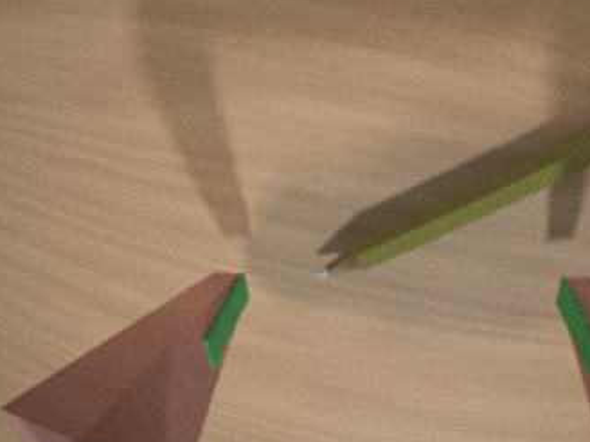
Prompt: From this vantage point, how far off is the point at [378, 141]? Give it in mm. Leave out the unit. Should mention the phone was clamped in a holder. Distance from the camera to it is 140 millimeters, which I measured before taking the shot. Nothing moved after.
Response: 140

